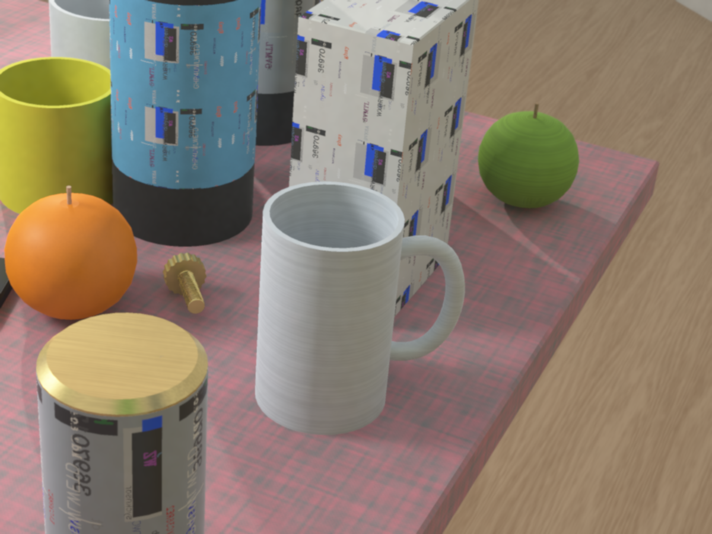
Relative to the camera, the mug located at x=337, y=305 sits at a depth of 65.9 cm.
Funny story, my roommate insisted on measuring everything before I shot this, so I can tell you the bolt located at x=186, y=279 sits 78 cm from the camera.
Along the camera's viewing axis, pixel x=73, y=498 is 53.6 cm out.
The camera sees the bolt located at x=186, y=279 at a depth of 78 cm.
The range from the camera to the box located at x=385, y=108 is 71.5 cm.
